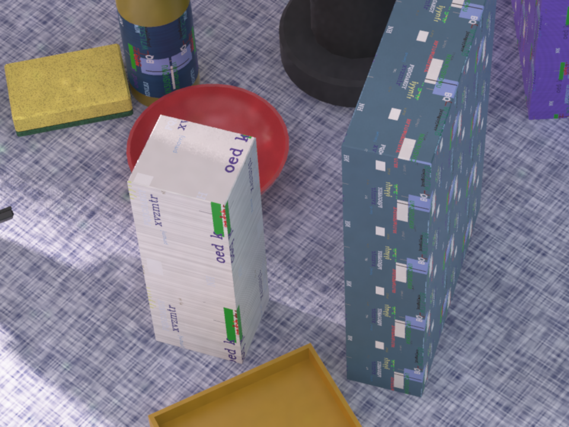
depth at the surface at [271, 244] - 56.8 inches
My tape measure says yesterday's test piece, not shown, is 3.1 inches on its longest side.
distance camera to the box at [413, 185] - 44.9 inches
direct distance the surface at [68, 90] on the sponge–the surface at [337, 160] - 9.5 inches
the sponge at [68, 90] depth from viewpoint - 59.8 inches
